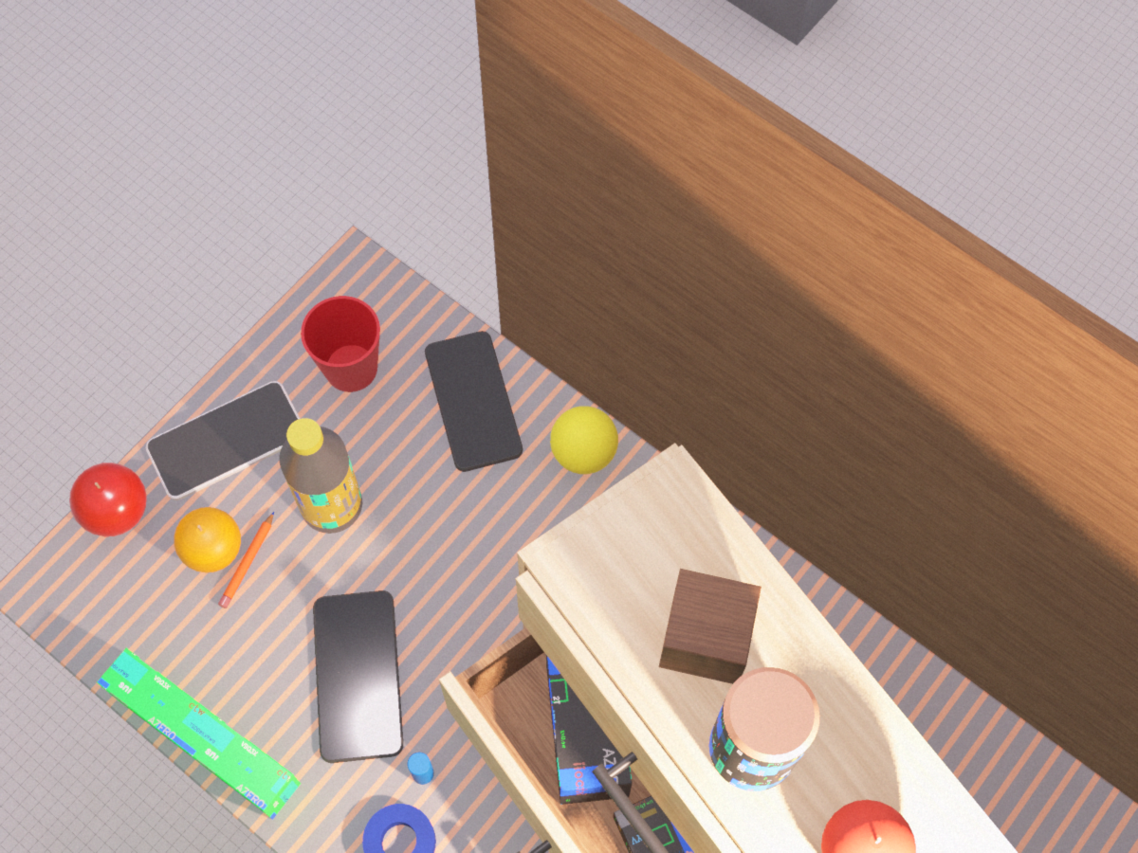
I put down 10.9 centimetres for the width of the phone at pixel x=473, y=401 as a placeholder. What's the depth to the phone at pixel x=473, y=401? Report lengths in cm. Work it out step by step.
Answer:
Physical size ≈ 6.8 cm
Edge pixels: (440, 409), (506, 392)
Apparent size = √((506 - 440)² + (409 - 392)²) = 68 px
Focal length ≈ 1580 px
Distance = focal length × physical size / apparent size = 1580 × 6.8 / 68 = 158.0 cm
